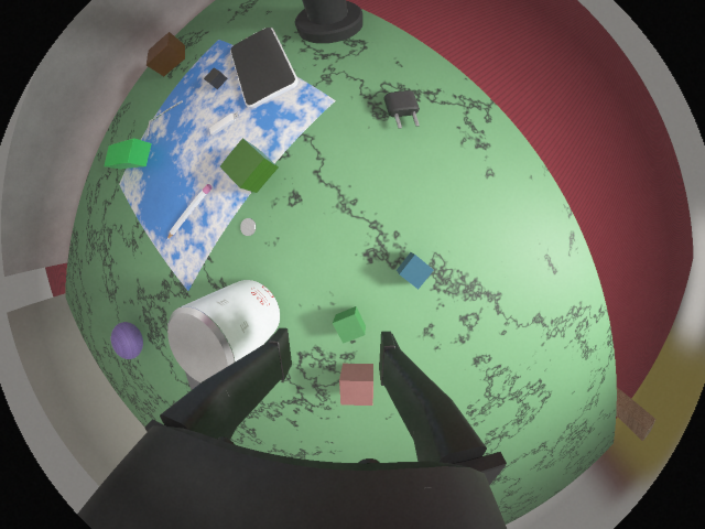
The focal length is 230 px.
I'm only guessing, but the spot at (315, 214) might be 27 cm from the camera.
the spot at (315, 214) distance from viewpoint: 23 cm
